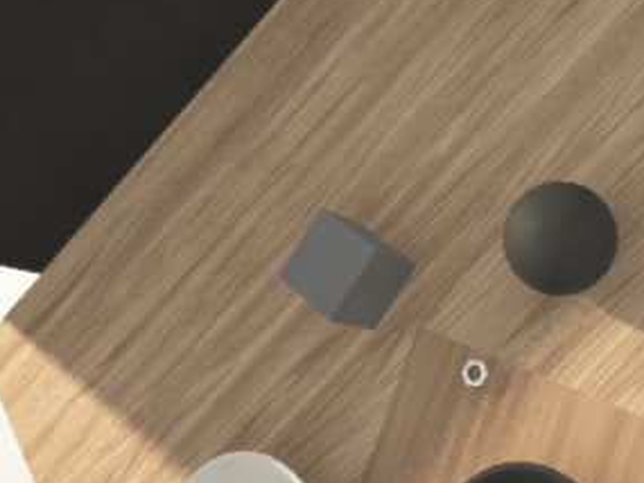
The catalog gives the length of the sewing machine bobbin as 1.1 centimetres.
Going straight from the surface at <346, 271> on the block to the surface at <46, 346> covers 28.8 centimetres.
